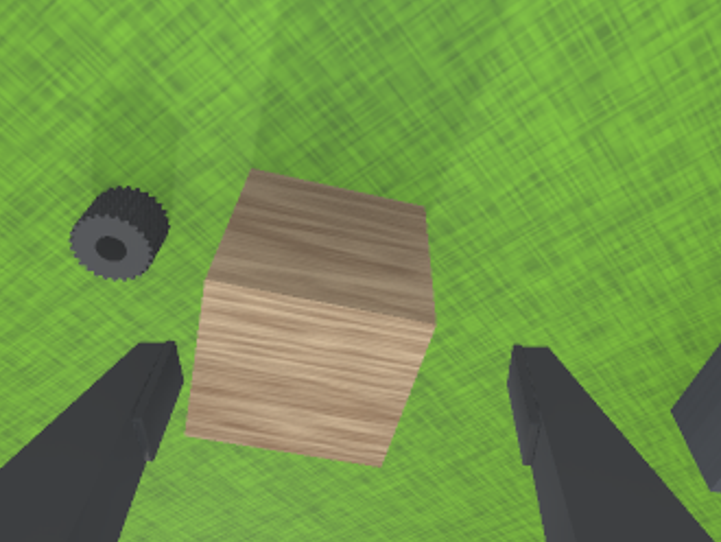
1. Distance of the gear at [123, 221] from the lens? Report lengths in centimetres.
16.2 cm
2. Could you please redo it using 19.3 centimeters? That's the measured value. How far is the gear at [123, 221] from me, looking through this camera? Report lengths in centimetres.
19.3 cm
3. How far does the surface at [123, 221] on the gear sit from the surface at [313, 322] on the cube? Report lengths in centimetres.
7.4 cm
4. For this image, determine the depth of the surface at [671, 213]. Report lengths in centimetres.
20.4 cm
